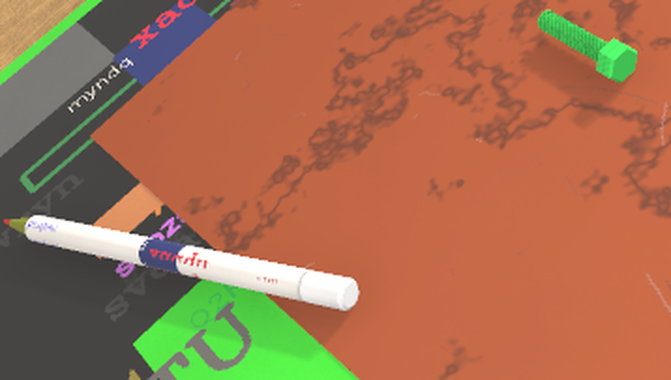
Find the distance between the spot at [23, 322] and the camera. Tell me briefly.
The camera is separated from the spot at [23, 322] by 12 inches.
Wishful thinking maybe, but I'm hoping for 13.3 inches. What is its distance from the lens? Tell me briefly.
The range from the camera to the spot at [23, 322] is 12 inches.
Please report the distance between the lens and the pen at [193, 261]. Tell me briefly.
The range from the camera to the pen at [193, 261] is 10.8 inches.
